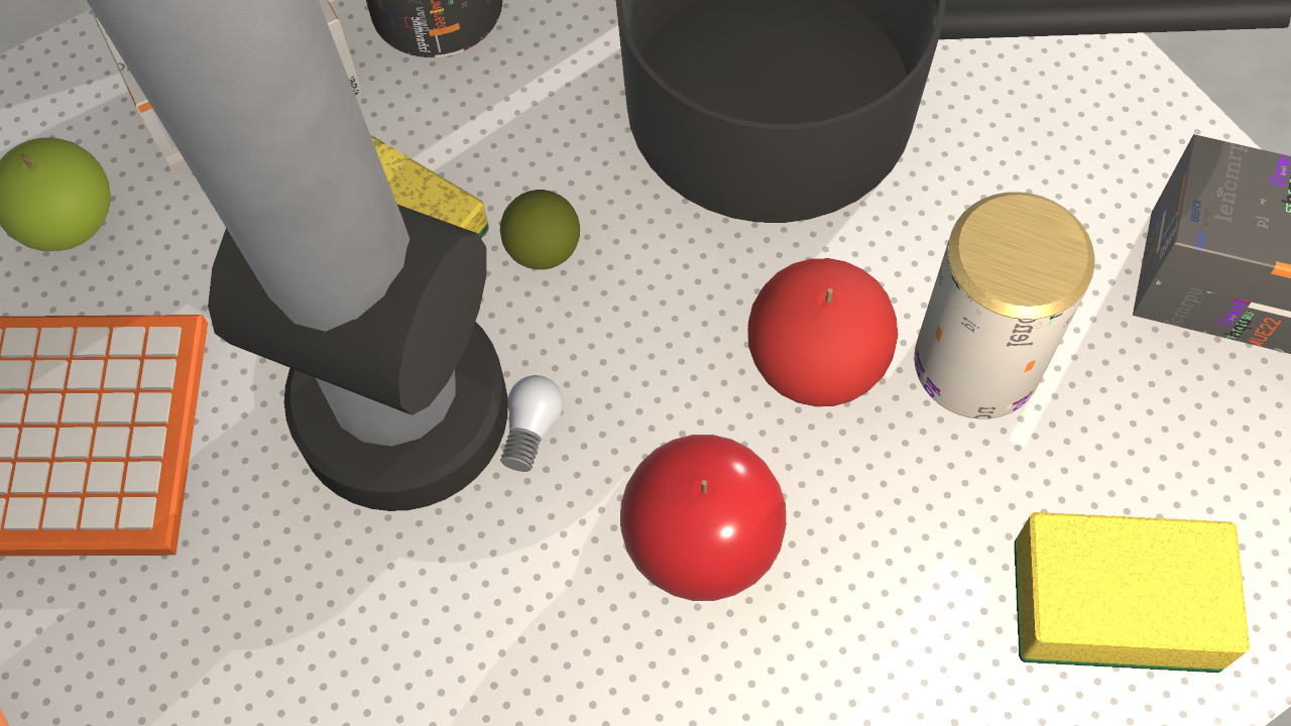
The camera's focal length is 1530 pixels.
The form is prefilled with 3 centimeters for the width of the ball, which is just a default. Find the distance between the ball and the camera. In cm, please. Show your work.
Actual span ~ 4.1 cm
Edges: (512, 201), (567, 257)
Apparent span = sqrt((567 - 512)**2 + (257 - 201)**2) = 78 px
Distance from the camera = focal length * actual span / apparent span = 1530 * 4.1 / 78 = 80.4 cm
